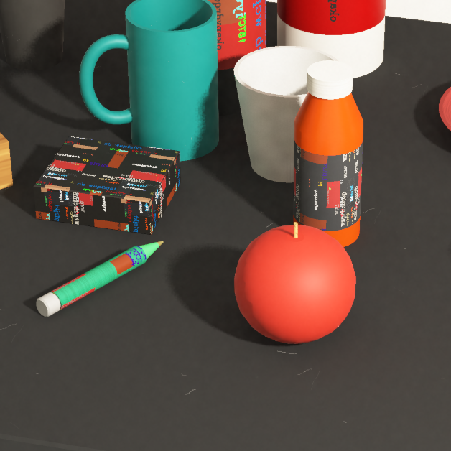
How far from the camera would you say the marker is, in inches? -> About 44.1 inches from the camera.
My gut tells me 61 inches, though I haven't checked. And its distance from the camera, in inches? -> 44.1 inches, roughly.
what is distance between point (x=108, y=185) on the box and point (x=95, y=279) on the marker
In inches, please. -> Around 3.6 inches, point to point.
